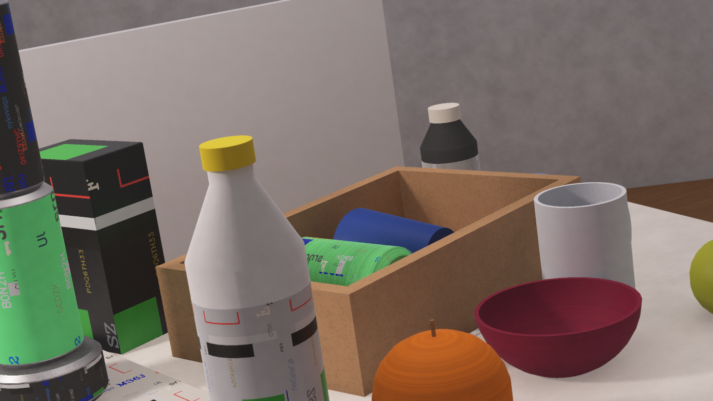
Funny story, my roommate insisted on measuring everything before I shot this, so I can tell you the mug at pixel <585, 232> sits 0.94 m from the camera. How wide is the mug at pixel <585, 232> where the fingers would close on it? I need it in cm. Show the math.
Distance = 94.0 cm (as stated)
Edge pixels: (538, 240), (631, 234)
Apparent size = √((631 − 538)² + (240 − 234)²) = 93 px
Focal length ≈ 1290 px
Physical size = distance × apparent size / focal length = 94.0 × 93 / 1290 = 6.8 cm
